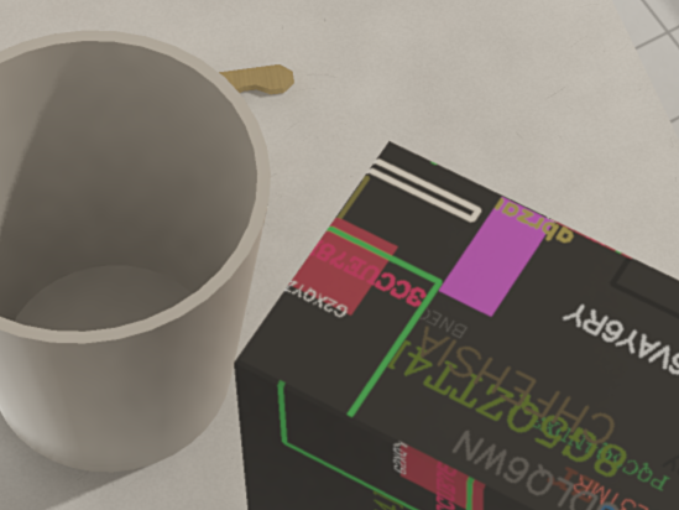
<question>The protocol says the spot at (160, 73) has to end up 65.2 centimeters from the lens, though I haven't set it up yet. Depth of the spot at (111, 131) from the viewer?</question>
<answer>84.6 centimeters.</answer>
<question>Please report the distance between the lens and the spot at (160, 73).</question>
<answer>82.6 centimeters.</answer>
